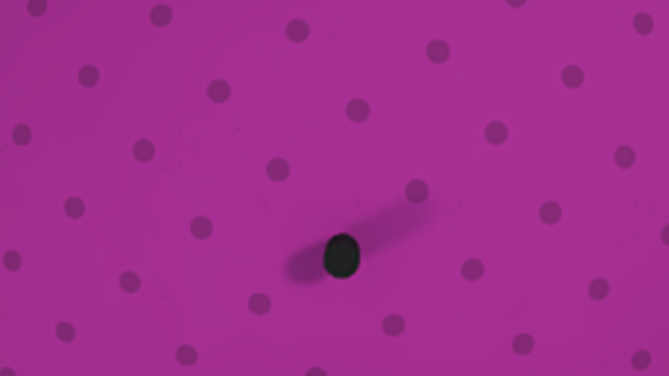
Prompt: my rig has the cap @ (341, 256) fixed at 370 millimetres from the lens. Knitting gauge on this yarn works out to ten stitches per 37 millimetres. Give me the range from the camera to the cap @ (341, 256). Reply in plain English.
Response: You said it's 370 millimetres.

